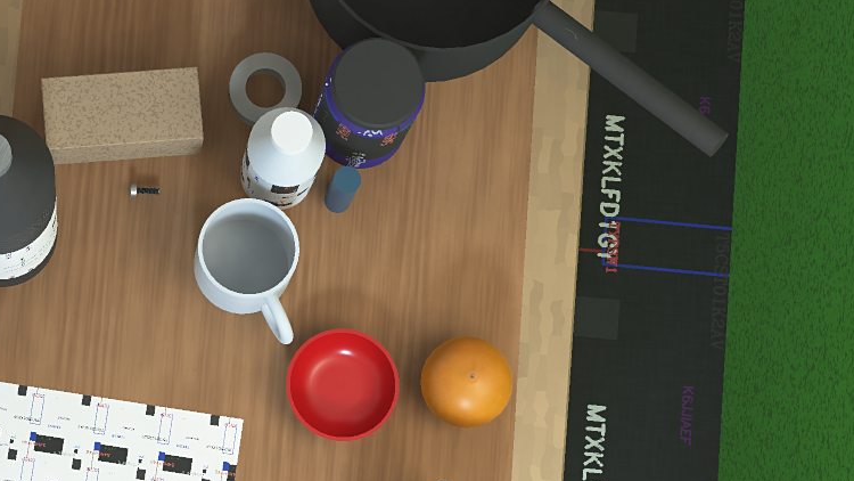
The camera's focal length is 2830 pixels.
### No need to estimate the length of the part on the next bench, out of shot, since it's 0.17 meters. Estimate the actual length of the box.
The span of the box along its longest direction is 0.12 meters.

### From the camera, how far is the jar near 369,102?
The camera sees the jar near 369,102 at a depth of 2.09 meters.

